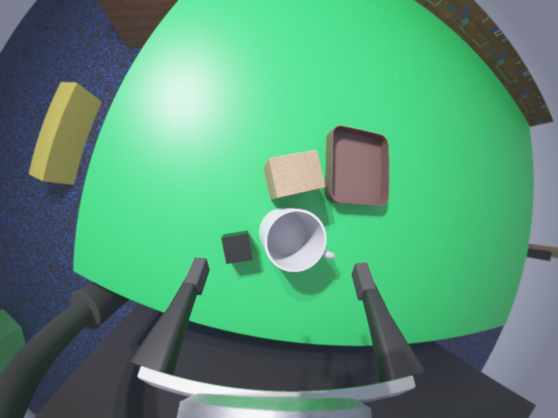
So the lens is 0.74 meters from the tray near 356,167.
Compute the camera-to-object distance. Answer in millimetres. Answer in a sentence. The camera is 740 mm from the tray near 356,167.
